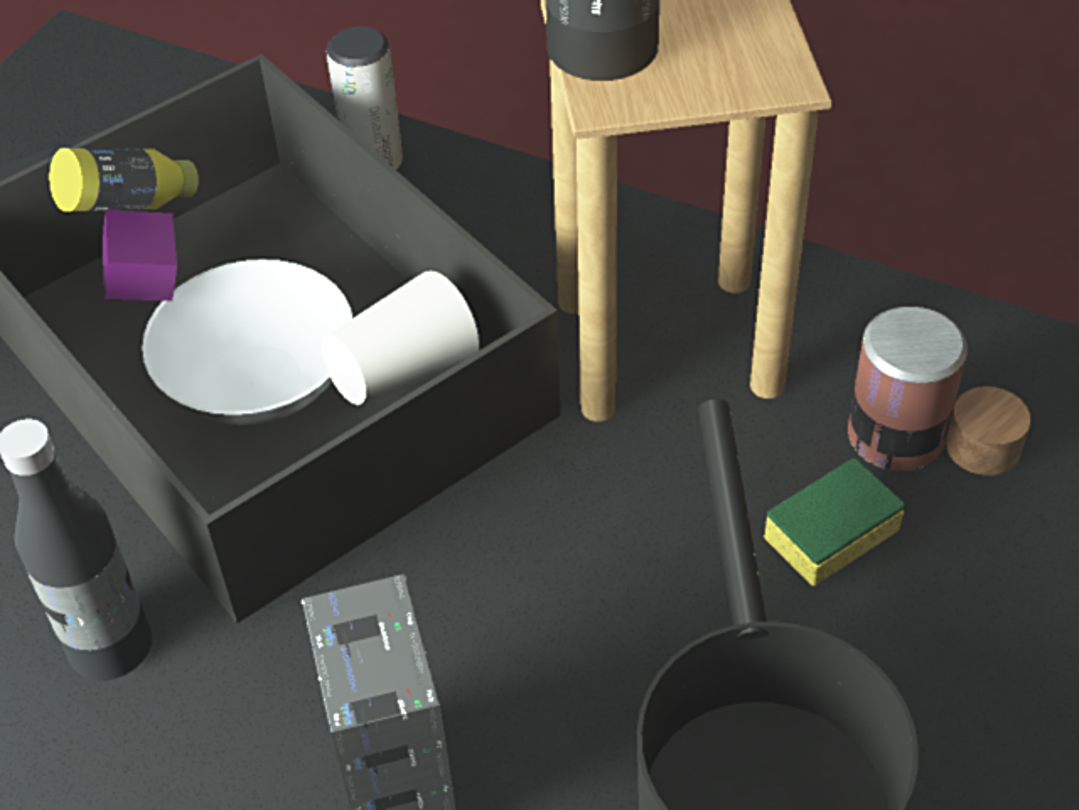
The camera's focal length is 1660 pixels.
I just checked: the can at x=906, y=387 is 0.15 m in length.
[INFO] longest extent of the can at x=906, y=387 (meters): 0.15
